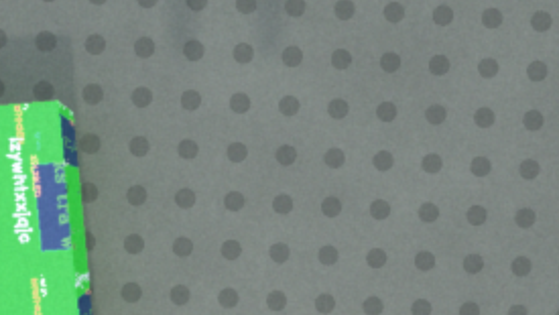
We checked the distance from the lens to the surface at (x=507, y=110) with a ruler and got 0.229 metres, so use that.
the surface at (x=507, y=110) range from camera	0.229 metres
